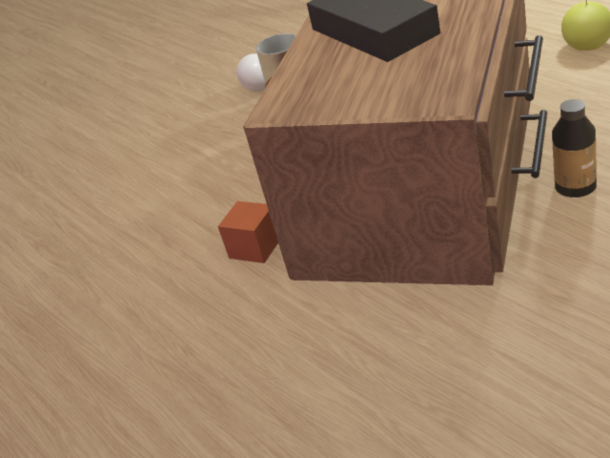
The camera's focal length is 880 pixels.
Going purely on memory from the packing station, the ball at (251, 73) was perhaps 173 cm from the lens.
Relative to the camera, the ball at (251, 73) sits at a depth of 154.6 cm.
